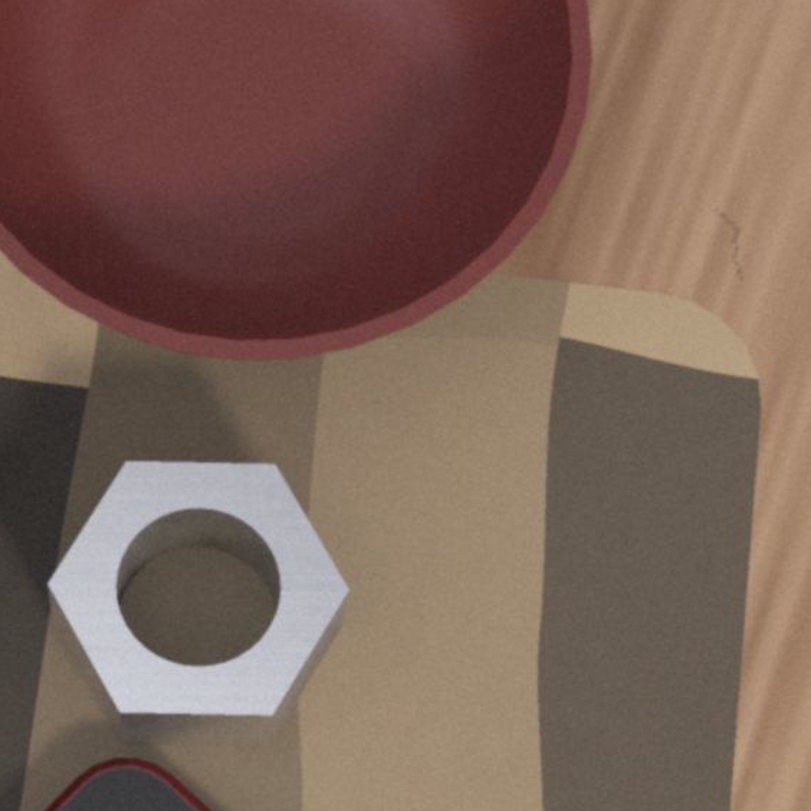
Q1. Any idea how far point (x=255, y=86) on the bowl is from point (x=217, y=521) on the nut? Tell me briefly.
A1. Estimated: 3 inches.

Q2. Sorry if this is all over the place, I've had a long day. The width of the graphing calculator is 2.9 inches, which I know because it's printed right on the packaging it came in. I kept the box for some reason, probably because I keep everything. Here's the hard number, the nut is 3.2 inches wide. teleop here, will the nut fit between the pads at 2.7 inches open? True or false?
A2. False

